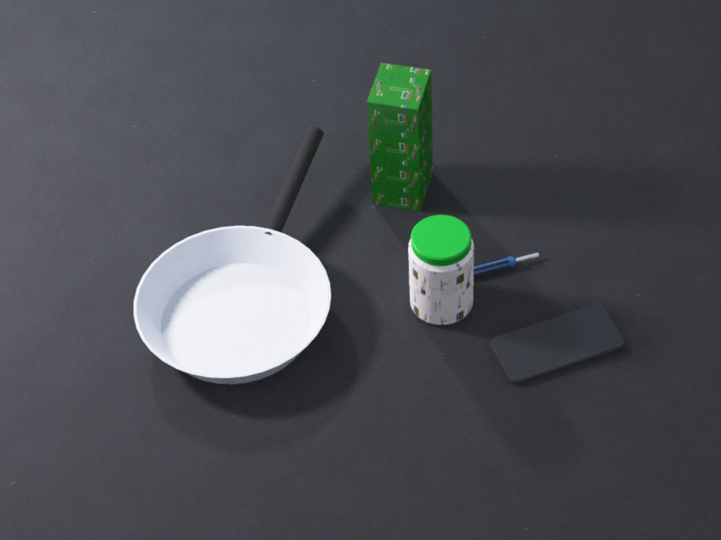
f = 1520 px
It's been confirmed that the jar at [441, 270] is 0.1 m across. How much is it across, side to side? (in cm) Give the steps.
Physical size ~ 10.0 cm (your figure)
Answer: 10.0 cm
